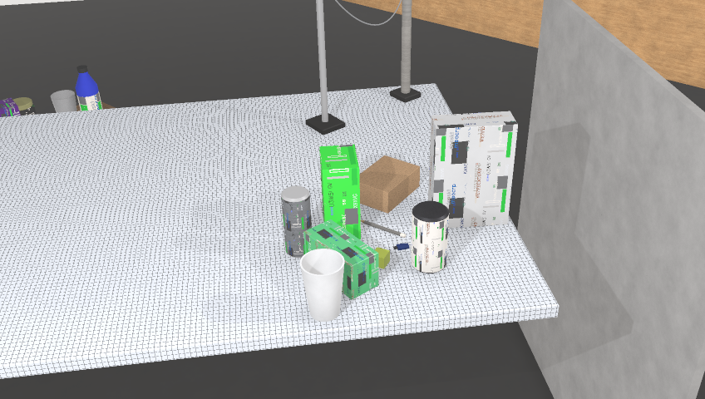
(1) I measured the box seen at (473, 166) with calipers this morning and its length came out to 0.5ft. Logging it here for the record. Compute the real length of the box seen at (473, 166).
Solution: 0.5ft
